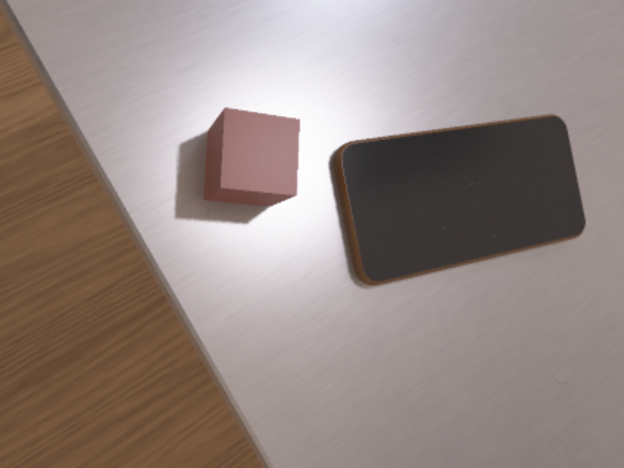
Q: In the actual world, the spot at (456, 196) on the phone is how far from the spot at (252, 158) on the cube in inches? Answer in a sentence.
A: Between the spot at (456, 196) on the phone and the spot at (252, 158) on the cube, the distance is 5.1 in.
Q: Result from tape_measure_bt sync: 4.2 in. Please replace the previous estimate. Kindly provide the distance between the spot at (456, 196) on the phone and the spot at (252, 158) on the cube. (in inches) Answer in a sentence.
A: The distance from the spot at (456, 196) on the phone to the spot at (252, 158) on the cube is 4.2 in.
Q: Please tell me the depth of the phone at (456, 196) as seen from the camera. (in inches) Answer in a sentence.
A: In camera coordinates, the phone at (456, 196) has a depth of 9.4 in.
